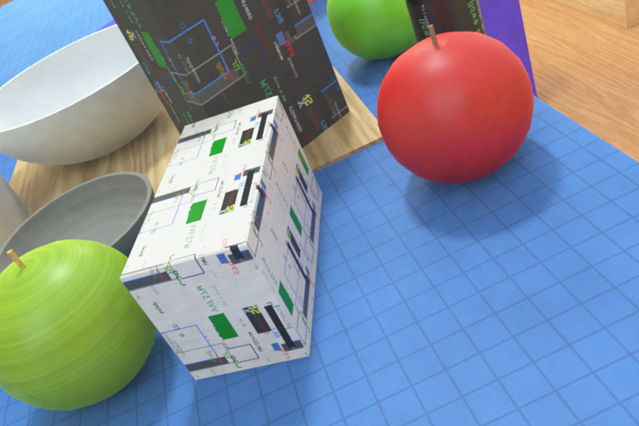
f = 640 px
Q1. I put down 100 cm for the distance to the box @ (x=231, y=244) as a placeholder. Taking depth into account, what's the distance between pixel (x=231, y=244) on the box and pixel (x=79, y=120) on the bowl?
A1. About 28.9 cm.

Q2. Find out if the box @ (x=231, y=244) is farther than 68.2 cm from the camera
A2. No.

